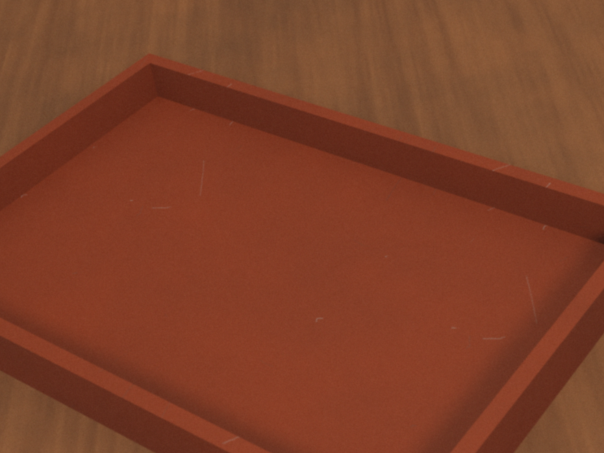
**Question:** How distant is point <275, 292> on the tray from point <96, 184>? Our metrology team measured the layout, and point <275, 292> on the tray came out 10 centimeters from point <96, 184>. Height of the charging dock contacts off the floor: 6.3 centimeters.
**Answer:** 10 centimeters.

